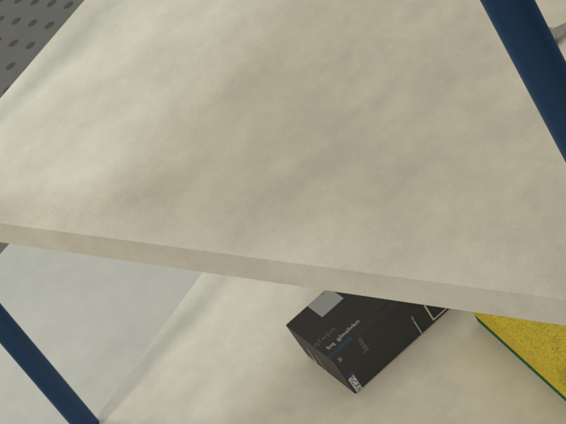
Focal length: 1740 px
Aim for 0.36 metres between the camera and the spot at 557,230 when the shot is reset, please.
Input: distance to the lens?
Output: Approximately 0.698 metres
